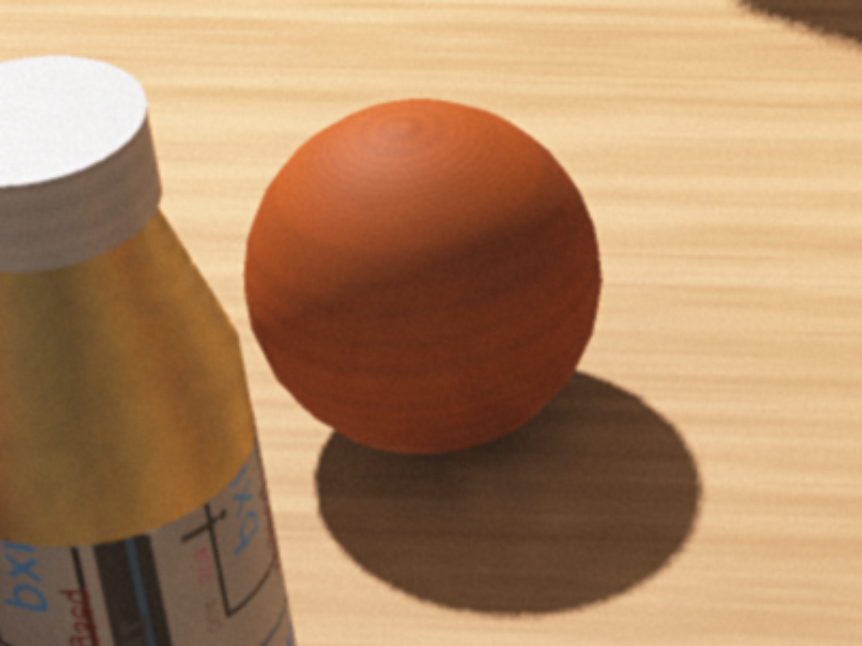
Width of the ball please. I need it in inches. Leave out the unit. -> 2.2
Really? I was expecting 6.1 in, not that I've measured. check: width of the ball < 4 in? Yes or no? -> Yes
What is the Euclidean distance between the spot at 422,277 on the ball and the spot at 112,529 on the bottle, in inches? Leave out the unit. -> 4.4
